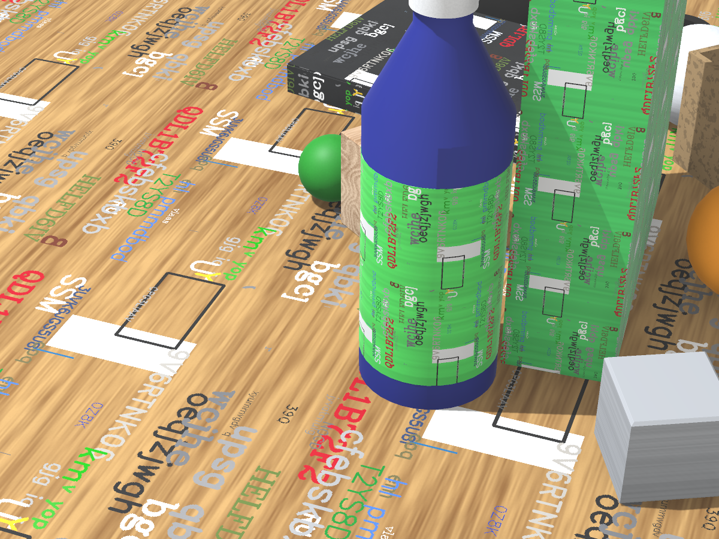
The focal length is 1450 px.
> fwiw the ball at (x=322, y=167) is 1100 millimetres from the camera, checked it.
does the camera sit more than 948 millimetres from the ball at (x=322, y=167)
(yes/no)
Yes.
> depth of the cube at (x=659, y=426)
825 millimetres.
